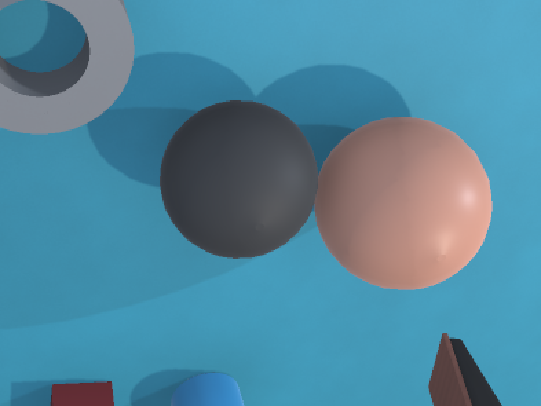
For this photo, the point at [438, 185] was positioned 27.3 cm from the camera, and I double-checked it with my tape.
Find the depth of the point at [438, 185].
It's 27.3 cm away.

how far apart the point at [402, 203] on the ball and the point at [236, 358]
I get 17.6 cm.

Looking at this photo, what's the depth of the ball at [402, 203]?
Depth: 27.2 cm.

